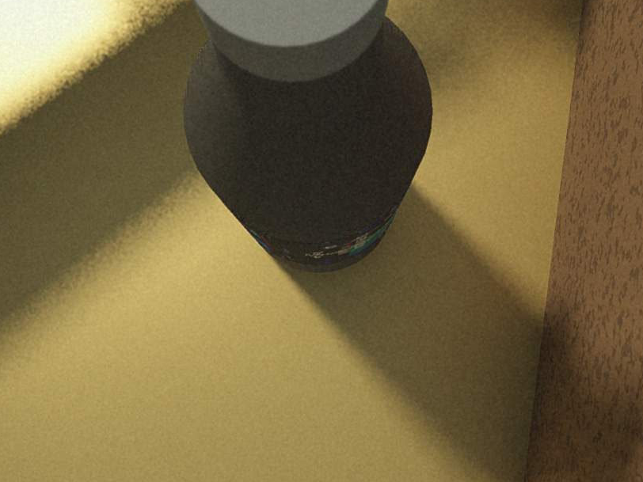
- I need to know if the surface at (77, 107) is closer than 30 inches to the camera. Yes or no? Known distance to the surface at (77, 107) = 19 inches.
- yes
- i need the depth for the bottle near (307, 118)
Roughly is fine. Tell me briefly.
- The range from the camera to the bottle near (307, 118) is 8 inches.
